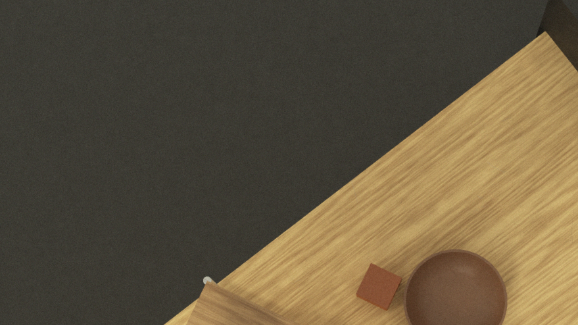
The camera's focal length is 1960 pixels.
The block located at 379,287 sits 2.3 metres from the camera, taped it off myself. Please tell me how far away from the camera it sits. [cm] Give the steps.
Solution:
Depth = 230.0 cm (given)
So the depth is 230.0 cm.
